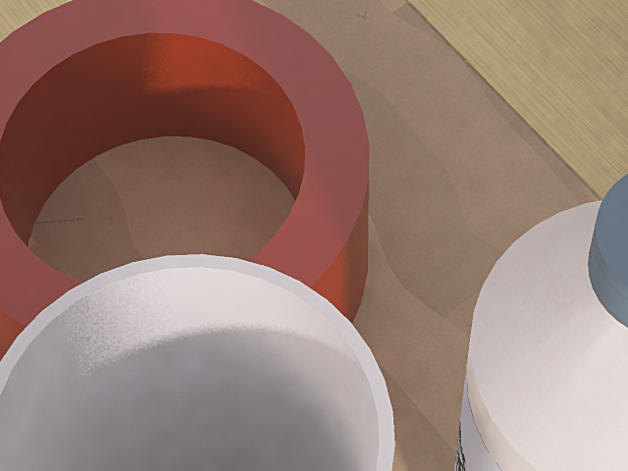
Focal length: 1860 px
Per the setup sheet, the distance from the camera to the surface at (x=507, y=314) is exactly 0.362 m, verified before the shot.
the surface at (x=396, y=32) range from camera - 0.534 m
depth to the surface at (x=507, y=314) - 0.362 m
